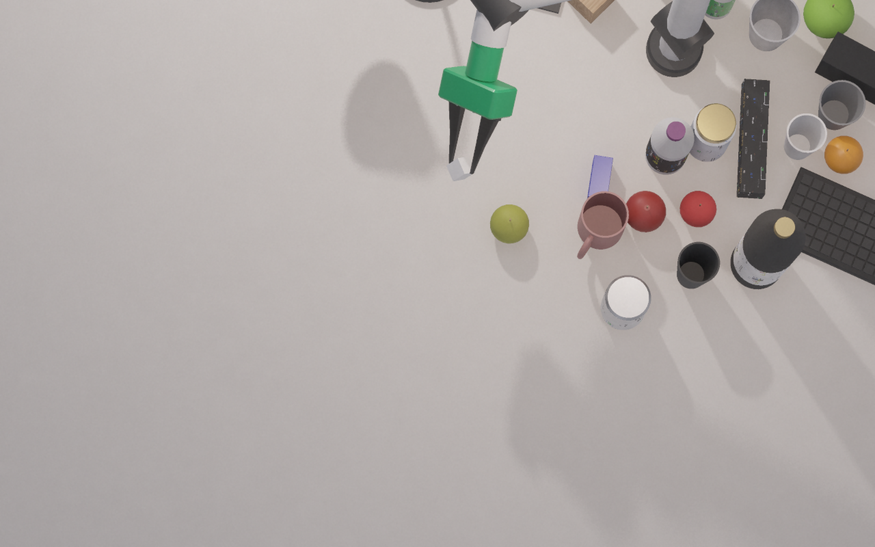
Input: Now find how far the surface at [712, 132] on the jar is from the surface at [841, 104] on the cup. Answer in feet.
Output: 0.9
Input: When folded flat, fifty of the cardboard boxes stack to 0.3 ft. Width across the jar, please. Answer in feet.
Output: 0.2
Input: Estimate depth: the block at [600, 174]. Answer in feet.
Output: 12.4
